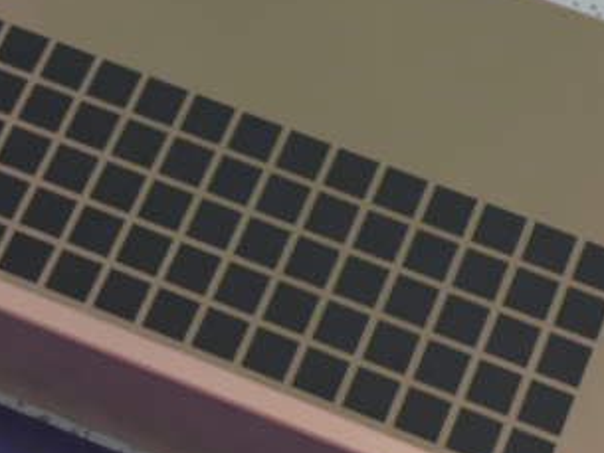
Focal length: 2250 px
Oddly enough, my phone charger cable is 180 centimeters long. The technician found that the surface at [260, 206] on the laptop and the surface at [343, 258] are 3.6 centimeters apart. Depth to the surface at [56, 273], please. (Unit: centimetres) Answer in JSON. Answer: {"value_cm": 81}
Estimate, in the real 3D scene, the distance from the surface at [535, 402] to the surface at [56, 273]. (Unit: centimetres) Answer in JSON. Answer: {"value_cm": 17.6}
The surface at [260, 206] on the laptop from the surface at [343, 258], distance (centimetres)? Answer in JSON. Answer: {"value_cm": 3.6}
